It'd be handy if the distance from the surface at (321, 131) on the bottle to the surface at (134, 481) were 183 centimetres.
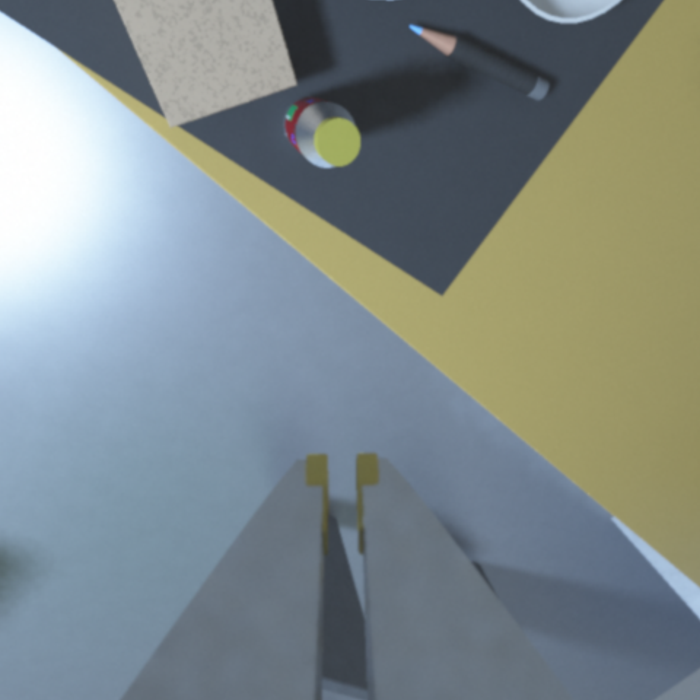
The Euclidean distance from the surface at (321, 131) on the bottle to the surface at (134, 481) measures 151.5 centimetres.
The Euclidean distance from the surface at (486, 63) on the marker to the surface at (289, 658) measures 49.6 centimetres.
